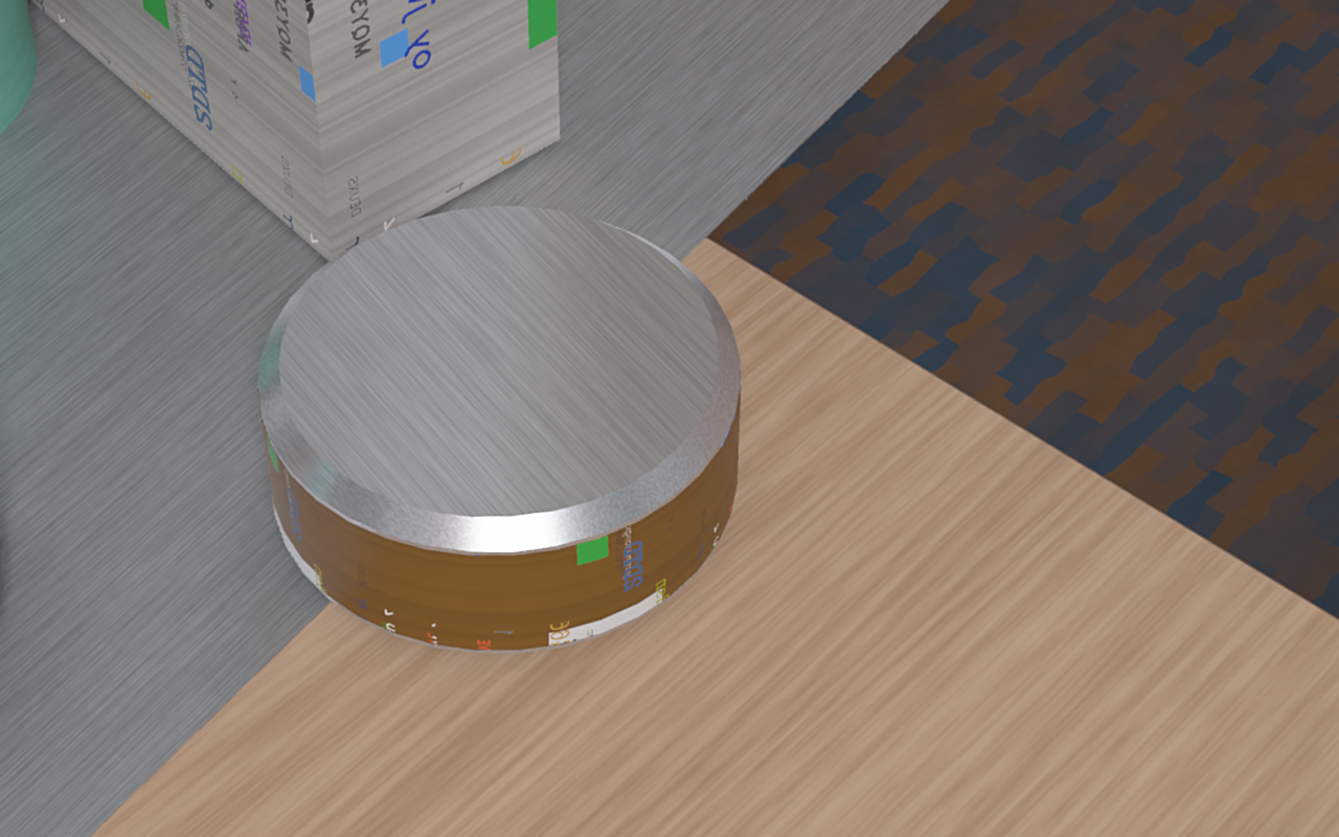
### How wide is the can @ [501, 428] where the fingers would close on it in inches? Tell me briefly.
The can @ [501, 428] has a width of 3.2 inches.

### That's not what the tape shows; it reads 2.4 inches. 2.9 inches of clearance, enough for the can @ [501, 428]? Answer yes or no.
yes

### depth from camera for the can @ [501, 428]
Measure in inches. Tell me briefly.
In camera coordinates, the can @ [501, 428] has a depth of 14.3 inches.

